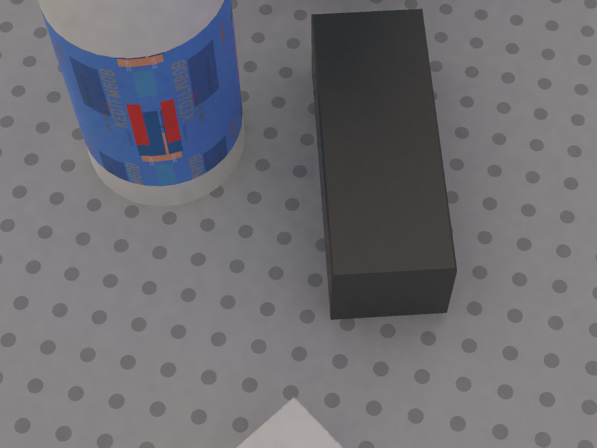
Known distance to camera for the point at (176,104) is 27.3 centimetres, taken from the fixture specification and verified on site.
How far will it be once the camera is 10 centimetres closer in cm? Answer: Going by the figure you gave, it's 17.3 centimetres.
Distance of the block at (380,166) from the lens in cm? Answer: The camera is 28.8 centimetres from the block at (380,166).
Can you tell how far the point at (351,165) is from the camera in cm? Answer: Depth: 28.8 centimetres.
